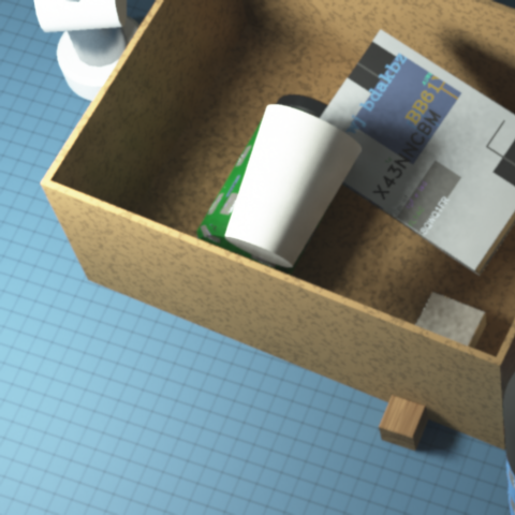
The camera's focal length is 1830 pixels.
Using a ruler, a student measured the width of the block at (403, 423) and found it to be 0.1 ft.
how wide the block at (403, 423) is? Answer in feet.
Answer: 0.1 ft
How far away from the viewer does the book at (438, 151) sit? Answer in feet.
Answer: 4.4 ft
